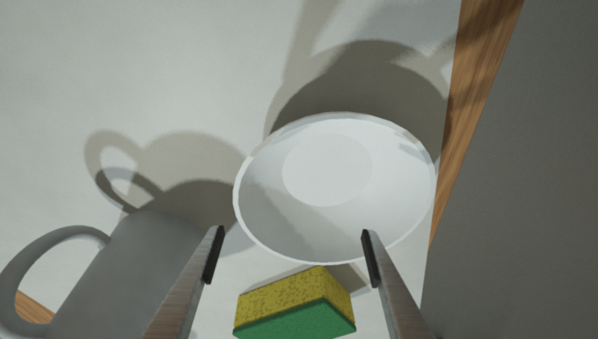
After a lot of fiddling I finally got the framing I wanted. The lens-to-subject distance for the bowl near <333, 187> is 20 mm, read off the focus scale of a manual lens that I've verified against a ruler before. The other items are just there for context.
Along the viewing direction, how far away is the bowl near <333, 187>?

It looks closer to 20 centimetres, so I'd double-check that 20 mm.

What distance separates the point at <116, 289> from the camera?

~16 centimetres

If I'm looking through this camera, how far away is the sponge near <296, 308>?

~24.1 centimetres

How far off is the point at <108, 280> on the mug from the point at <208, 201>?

~7.8 centimetres

